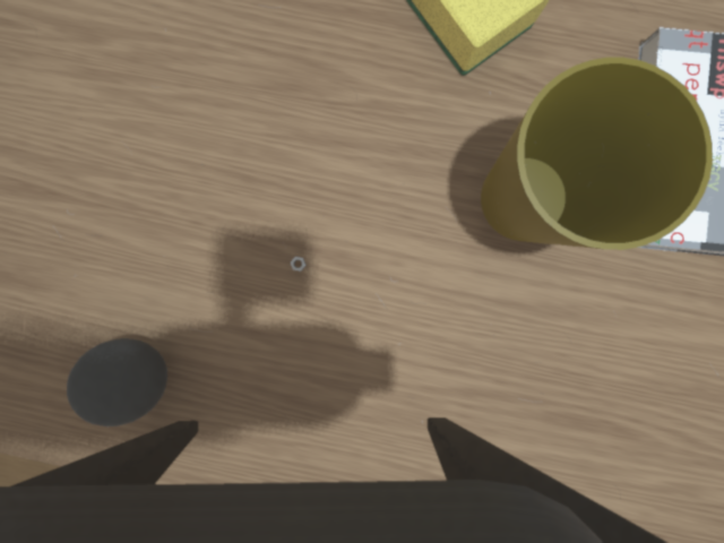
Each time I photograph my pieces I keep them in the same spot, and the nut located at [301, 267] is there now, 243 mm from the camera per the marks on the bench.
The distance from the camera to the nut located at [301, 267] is 243 mm.
